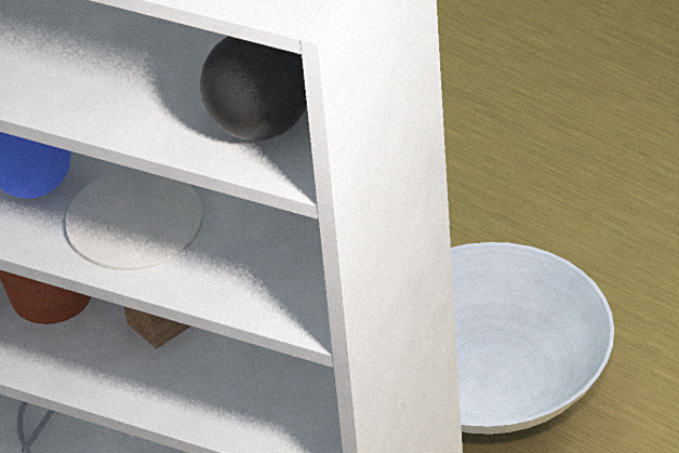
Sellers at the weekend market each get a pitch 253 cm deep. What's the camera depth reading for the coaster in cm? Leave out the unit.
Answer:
203
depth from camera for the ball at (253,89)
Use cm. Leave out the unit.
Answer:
183
